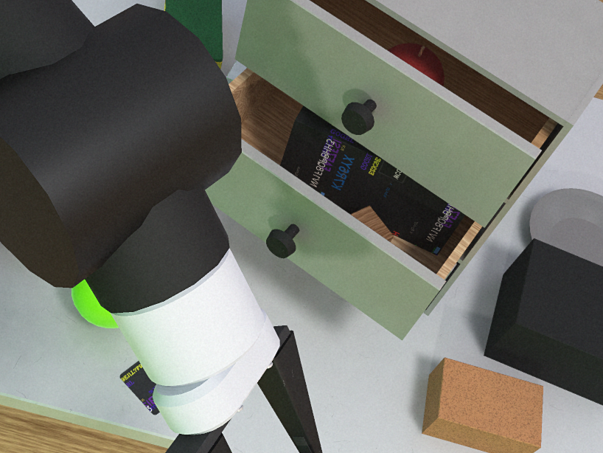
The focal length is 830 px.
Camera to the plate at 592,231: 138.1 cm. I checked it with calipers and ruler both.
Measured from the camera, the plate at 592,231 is 138.1 cm away.
